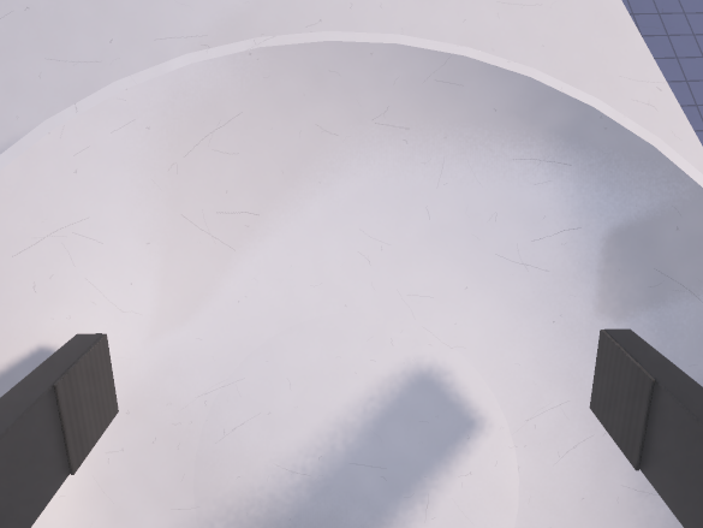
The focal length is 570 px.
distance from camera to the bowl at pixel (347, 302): 15.6 cm
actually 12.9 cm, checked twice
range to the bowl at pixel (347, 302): 12.9 cm
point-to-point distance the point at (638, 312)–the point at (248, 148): 9 cm
